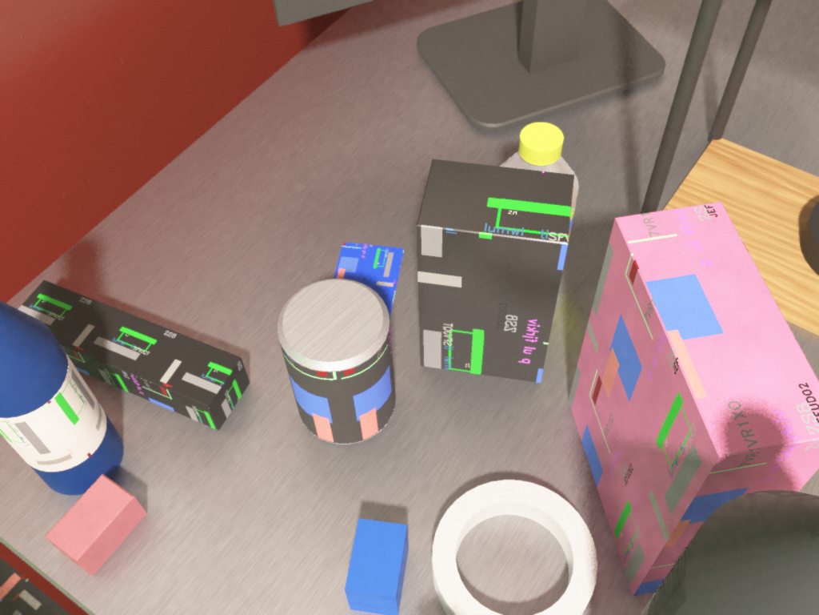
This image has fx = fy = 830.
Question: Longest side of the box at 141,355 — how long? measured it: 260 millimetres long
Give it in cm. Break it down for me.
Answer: Actual size ≈ 26.0 cm (from the question)
There's nothing to calculate: the length is 26.0 cm.
